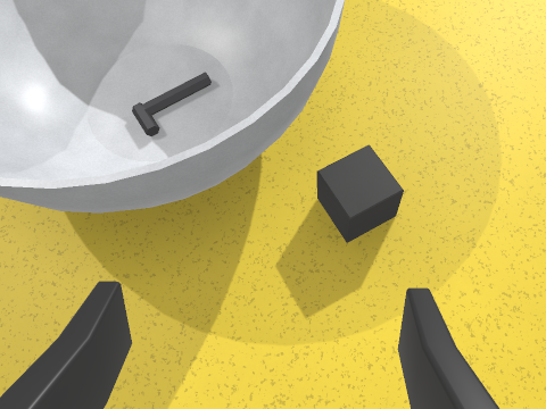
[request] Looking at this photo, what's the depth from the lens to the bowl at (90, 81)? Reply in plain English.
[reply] The depth is 29.2 centimeters.
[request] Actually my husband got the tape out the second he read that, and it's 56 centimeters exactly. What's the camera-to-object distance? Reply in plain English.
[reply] 56 centimeters from the camera.
